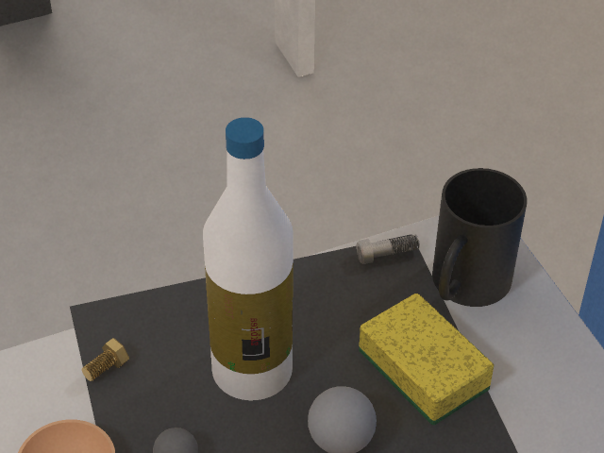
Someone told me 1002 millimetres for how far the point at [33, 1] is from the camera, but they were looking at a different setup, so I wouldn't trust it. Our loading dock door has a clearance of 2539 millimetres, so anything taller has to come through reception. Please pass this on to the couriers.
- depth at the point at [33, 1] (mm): 2887
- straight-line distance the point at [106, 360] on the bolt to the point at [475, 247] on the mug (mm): 361
